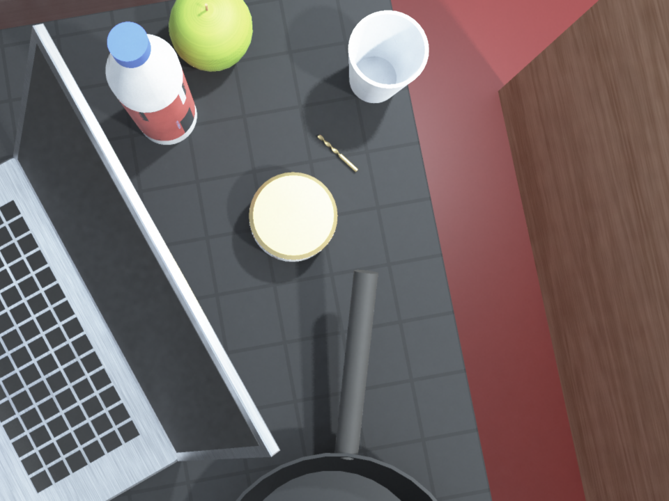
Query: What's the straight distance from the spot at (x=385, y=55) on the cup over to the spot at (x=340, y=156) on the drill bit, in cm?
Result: ~11.3 cm
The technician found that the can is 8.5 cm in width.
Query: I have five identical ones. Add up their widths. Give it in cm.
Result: 42.5 cm
